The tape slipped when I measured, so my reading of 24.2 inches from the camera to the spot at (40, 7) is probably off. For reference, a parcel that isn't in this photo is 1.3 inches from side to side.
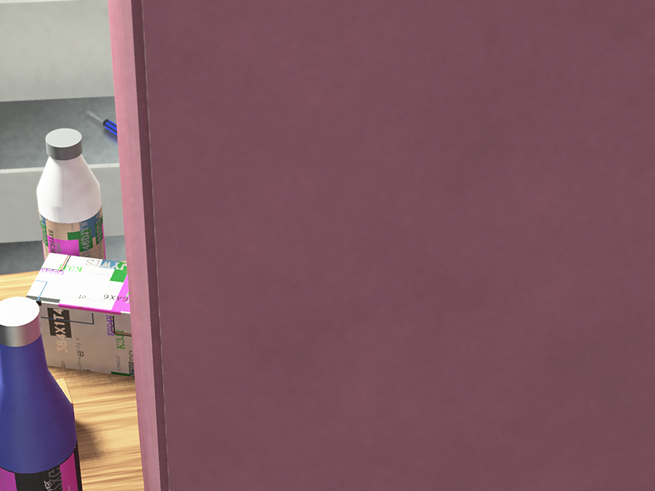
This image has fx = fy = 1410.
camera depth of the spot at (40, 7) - 131 inches.
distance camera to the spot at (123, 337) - 46.1 inches.
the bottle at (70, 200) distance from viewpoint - 46.8 inches.
